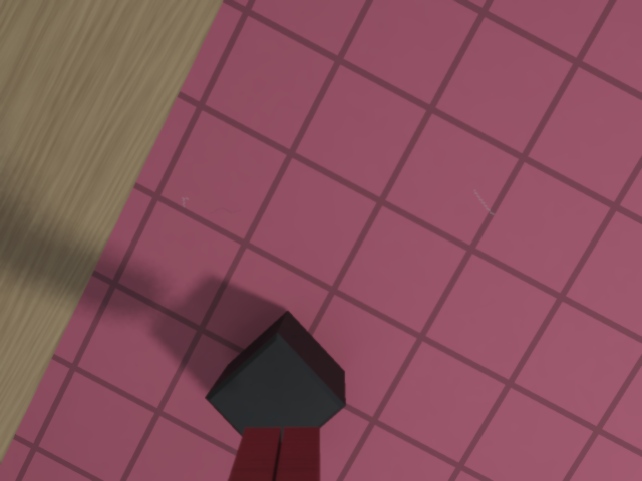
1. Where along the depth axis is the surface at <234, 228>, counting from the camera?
Roughly 17cm.
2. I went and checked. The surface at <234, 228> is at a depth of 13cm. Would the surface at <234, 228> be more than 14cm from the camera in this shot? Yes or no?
no
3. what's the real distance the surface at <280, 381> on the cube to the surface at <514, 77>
Straight line: 10cm.
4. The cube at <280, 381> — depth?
The camera is 11cm from the cube at <280, 381>.
